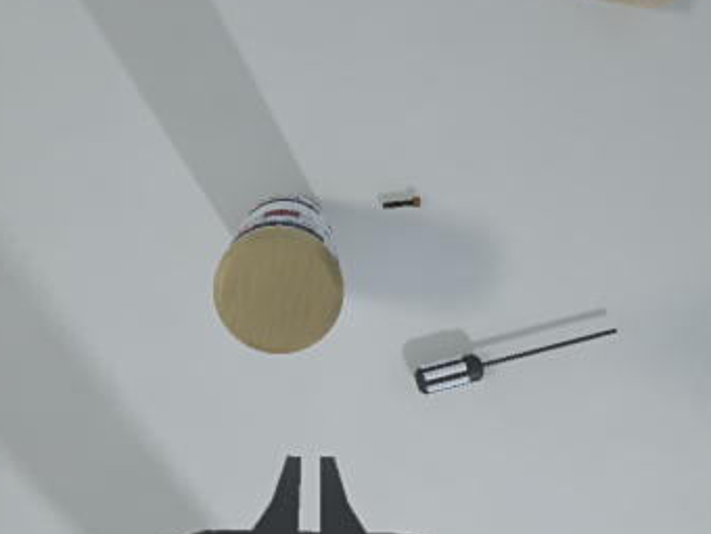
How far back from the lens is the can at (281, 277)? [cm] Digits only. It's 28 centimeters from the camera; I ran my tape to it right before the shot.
28
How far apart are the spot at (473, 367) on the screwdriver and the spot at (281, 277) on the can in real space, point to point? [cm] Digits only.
18.7
